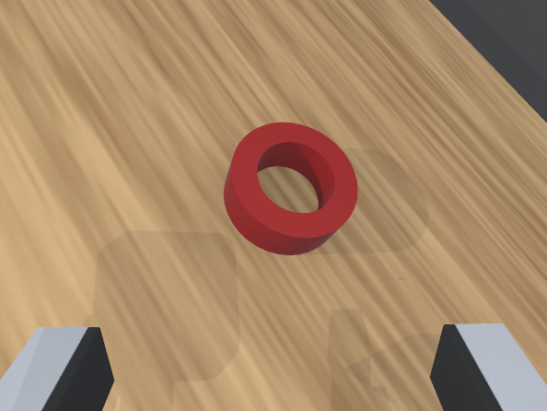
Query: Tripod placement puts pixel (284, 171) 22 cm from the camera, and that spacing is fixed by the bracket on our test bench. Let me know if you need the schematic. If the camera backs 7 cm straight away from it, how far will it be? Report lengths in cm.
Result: 29 cm
